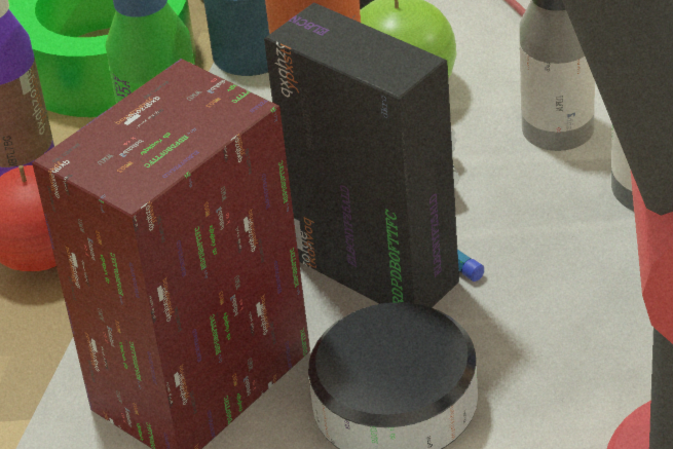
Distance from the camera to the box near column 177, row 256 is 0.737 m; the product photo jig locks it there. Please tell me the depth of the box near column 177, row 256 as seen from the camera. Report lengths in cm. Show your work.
Depth ≈ 73.7 cm (given)
There's nothing to calculate: the depth is 73.7 cm.
